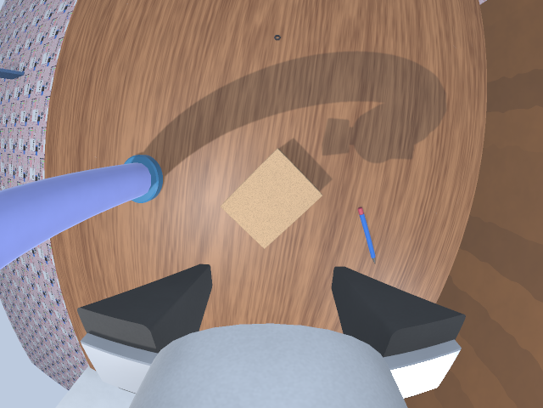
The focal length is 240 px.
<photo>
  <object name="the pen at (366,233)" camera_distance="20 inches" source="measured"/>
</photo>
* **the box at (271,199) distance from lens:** 17 inches
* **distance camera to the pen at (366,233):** 20 inches
